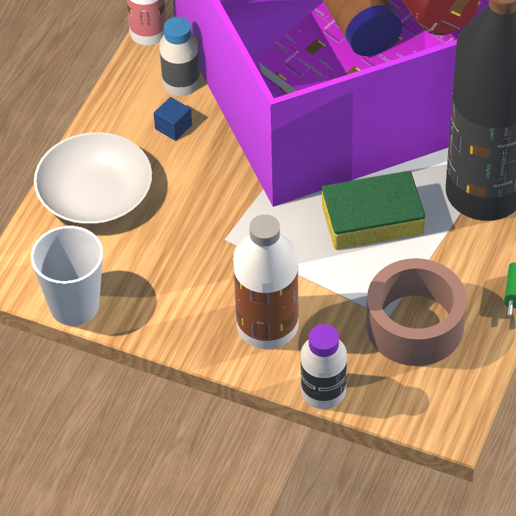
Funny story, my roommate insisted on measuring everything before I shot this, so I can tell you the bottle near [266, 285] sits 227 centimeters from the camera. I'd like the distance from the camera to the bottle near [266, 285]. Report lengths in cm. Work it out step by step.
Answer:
Depth = 227.0 cm, as given
So the depth is 227.0 cm.
